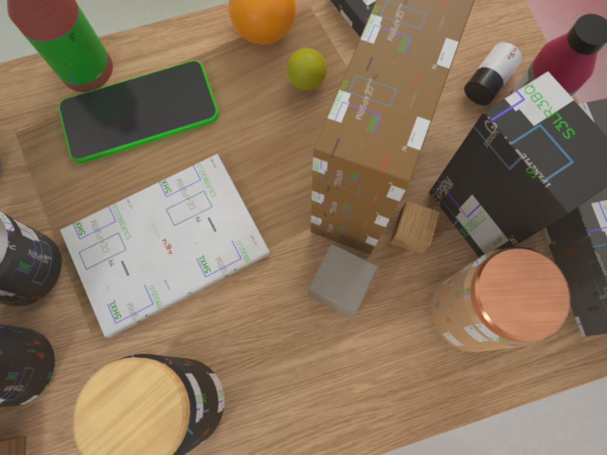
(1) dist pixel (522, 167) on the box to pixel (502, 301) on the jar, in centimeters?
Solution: 10
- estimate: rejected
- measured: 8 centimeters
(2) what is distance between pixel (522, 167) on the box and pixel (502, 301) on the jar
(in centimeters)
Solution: 8
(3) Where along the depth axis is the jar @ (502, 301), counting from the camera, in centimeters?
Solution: 30
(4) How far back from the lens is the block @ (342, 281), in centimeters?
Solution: 37
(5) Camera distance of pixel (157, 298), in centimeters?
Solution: 40
